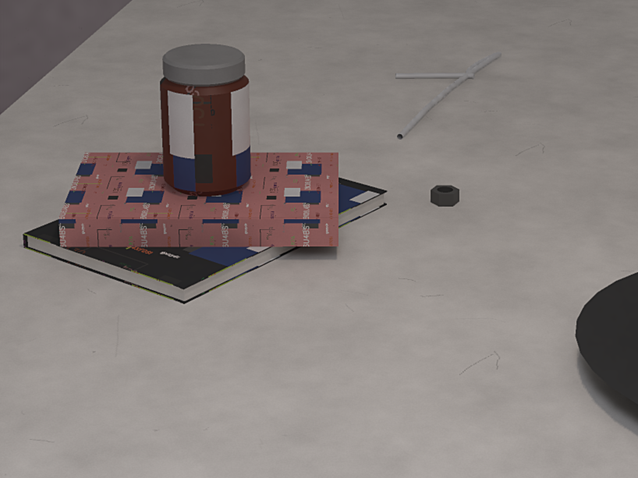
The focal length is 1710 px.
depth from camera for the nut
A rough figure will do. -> 129 centimeters.
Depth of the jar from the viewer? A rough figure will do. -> 119 centimeters.
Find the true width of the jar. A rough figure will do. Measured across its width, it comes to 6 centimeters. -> 6 centimeters.
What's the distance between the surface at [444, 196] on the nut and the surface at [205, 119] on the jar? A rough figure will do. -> 20 centimeters.
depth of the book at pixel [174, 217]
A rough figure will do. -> 116 centimeters.
